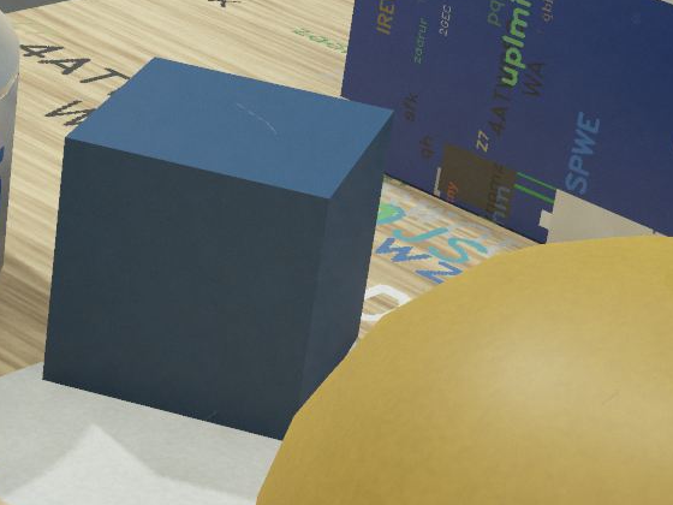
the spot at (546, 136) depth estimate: 12 inches.
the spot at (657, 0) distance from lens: 11.4 inches.
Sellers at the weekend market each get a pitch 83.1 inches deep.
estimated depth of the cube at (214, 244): 9.6 inches.
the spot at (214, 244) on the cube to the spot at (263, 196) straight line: 0.3 inches.
